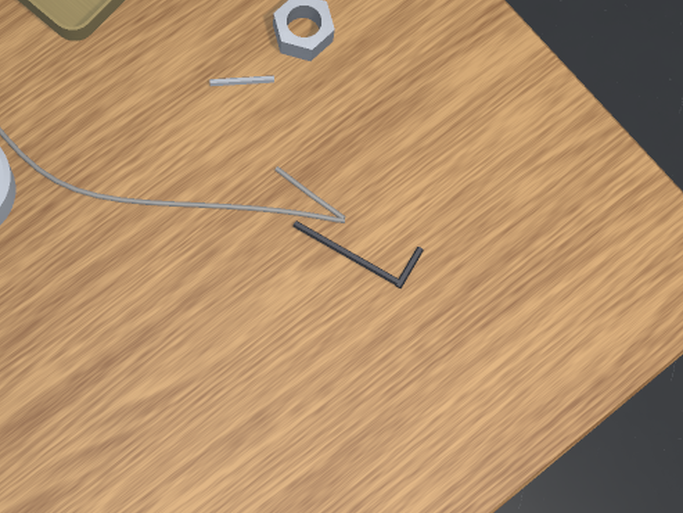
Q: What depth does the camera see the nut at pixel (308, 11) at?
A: 107.9 cm
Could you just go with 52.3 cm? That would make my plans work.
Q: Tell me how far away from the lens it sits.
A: 107.9 cm
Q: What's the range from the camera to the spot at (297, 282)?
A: 103.4 cm
